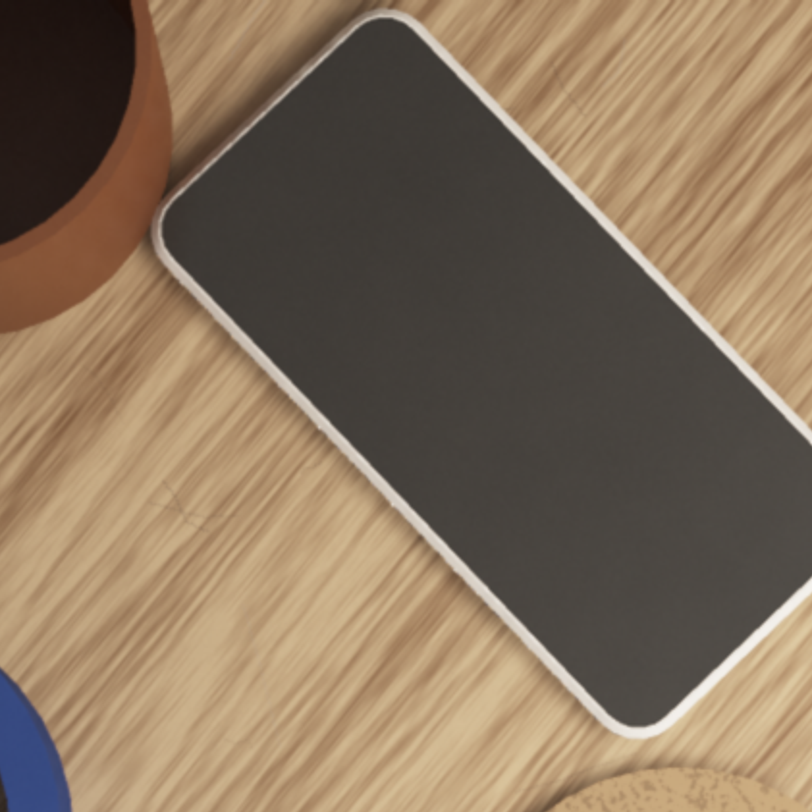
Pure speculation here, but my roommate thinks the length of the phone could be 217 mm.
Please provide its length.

151 mm

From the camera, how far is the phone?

1086 mm

